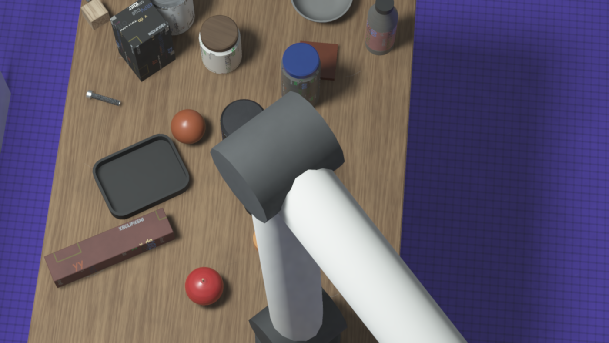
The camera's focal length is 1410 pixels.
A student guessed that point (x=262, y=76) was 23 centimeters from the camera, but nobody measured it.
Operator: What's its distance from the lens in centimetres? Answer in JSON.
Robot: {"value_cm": 236}
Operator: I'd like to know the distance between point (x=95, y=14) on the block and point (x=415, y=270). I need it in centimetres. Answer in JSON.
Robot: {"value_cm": 95}
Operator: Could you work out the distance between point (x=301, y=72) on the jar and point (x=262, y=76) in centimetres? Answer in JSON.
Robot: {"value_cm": 17}
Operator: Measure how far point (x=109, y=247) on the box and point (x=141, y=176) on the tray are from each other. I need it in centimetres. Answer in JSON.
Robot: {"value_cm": 14}
